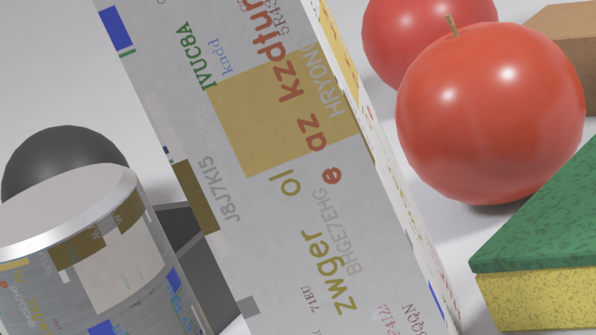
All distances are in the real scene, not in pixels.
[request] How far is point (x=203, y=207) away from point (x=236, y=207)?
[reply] 1.2 centimeters
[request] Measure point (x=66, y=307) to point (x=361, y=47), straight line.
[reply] 47.7 centimeters
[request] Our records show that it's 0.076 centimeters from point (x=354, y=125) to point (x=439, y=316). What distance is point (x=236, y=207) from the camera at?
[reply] 88.8 centimeters
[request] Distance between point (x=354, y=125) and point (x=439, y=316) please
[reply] 0.076 centimeters can't be right. It looks like about 8.1 centimeters.
